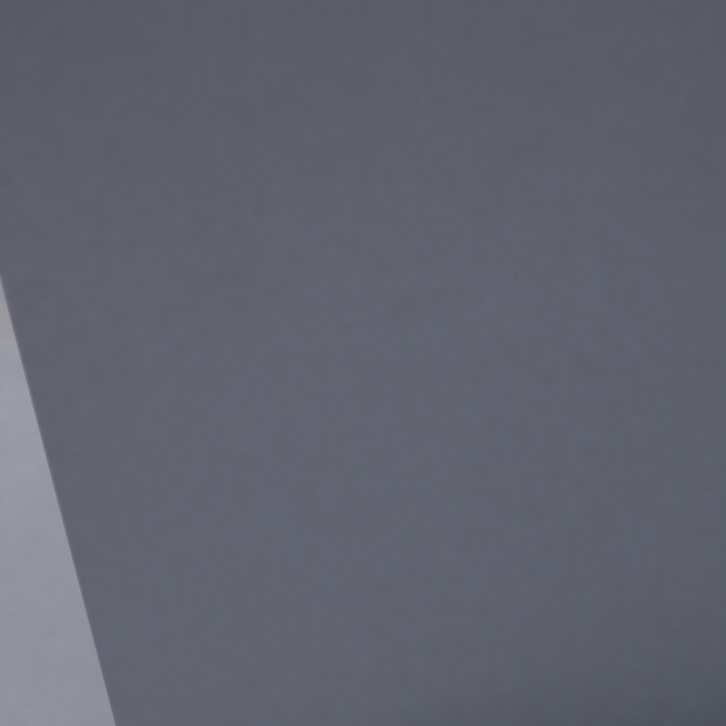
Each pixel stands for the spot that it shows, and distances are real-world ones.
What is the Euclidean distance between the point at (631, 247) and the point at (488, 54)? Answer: 3.8cm
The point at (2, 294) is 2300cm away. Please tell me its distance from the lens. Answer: I think there's been a mix-up: it looks like 40.3cm, not 2300cm.
